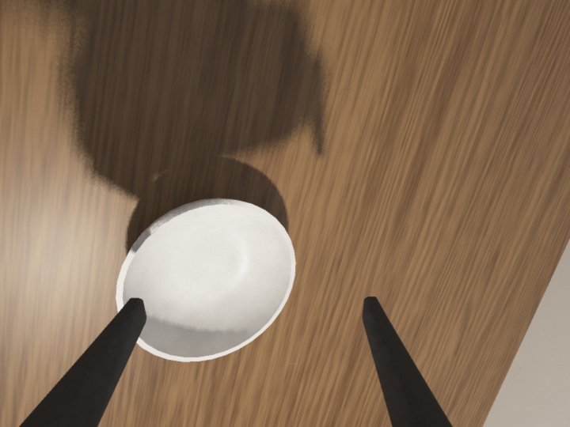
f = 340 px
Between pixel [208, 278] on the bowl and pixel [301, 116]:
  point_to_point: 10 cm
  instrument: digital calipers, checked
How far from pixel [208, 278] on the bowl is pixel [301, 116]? 10 cm
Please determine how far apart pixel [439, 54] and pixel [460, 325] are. 24.4 cm
